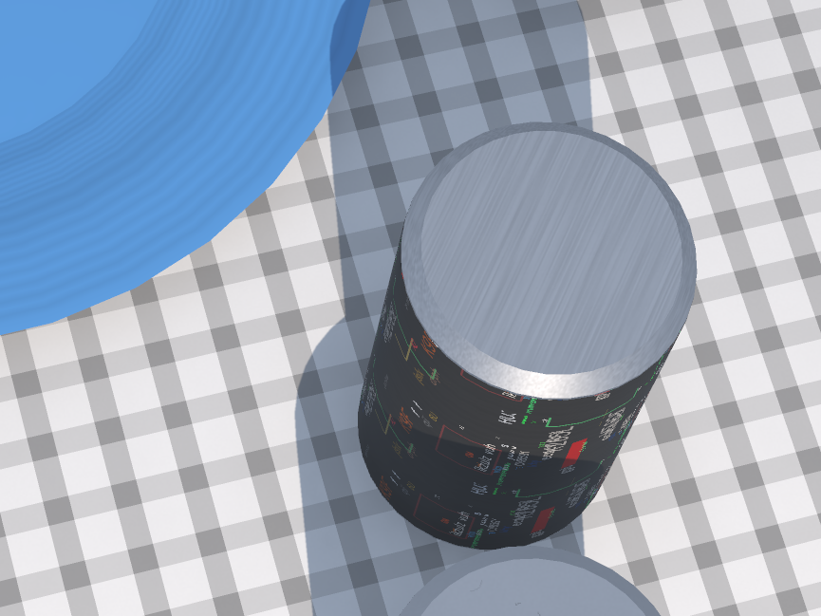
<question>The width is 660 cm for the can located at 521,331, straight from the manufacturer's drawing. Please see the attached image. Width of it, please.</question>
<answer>I think there's been a mix-up: it looks like 6.6 cm, not 660 cm.</answer>
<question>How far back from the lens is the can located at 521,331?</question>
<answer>approximately 64.8 cm</answer>
